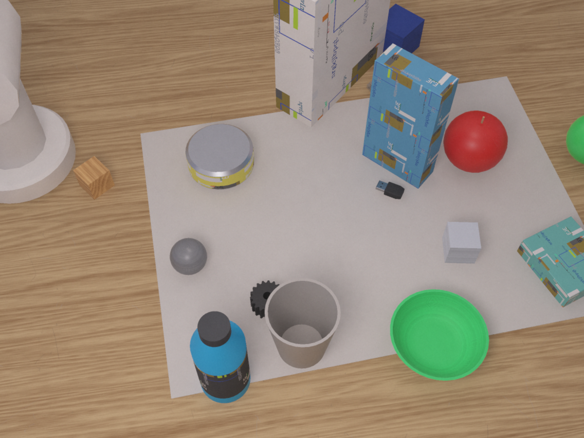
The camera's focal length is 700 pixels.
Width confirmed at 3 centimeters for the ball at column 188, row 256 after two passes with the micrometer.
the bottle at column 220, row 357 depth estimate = 47 centimeters
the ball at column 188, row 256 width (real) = 3 centimeters
